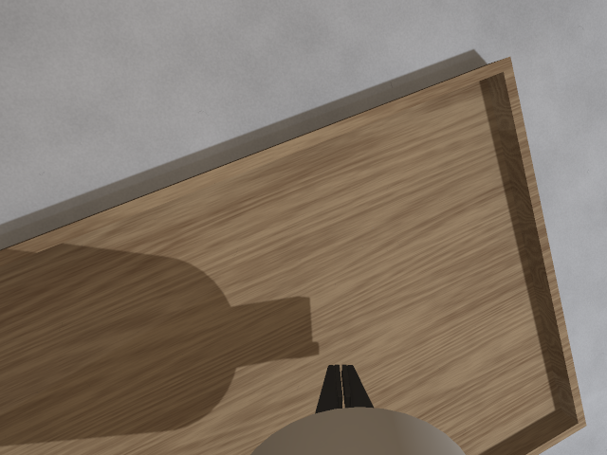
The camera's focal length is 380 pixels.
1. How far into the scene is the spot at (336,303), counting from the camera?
Estimated at 15.7 cm.
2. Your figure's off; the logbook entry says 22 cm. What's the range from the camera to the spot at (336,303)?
I'll go with the given 22 cm.
